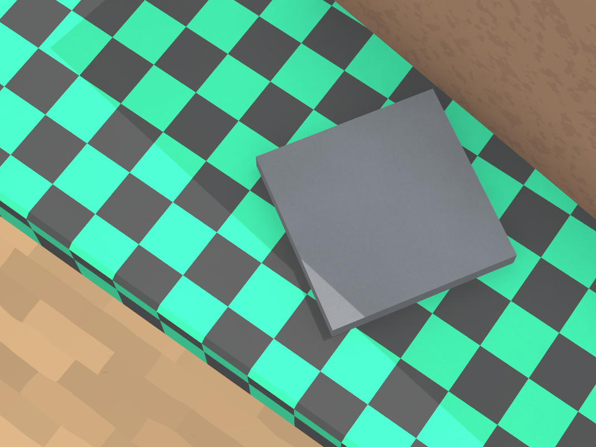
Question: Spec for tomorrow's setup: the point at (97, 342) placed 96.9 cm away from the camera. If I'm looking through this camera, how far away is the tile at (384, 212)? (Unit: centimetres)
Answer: 40.5

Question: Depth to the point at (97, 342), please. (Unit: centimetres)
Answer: 120.5

